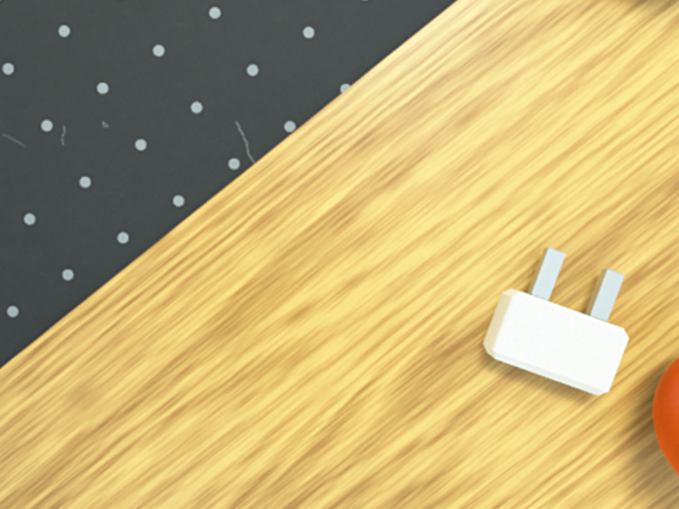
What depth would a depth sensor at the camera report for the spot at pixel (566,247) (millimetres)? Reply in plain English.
In camera coordinates, the spot at pixel (566,247) has a depth of 217 mm.
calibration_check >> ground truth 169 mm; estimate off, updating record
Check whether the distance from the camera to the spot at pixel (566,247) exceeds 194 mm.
Nope
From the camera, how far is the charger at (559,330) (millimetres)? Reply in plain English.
The charger at (559,330) has a depth from the camera of 159 mm.
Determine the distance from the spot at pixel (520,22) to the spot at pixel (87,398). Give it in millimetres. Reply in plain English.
Measured point to point, the spot at pixel (520,22) and the spot at pixel (87,398) are 161 mm apart.
